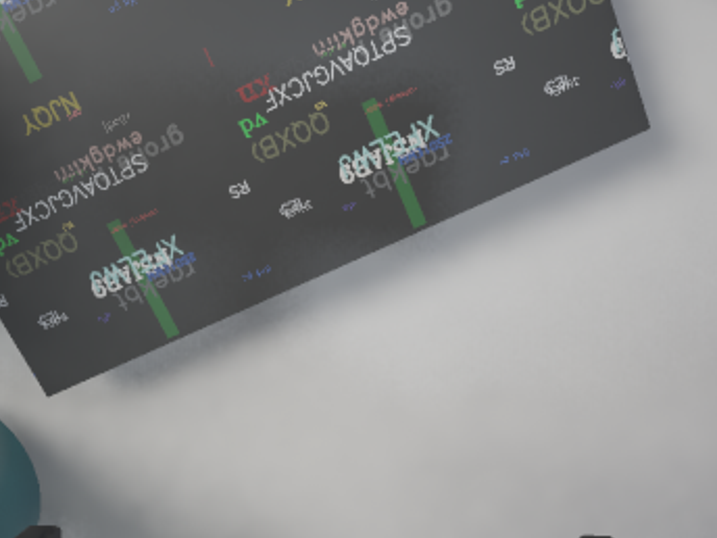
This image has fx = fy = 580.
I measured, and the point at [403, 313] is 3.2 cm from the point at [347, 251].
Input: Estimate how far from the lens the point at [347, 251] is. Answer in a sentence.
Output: Seen from the camera, the point at [347, 251] lies at a depth of 14.7 cm.
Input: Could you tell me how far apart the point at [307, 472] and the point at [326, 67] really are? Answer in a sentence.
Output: Taking depth into account, the point at [307, 472] and the point at [326, 67] are 11.7 cm apart.
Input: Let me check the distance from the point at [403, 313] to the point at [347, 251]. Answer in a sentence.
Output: Measured point to point, the point at [403, 313] and the point at [347, 251] are 3.2 cm apart.
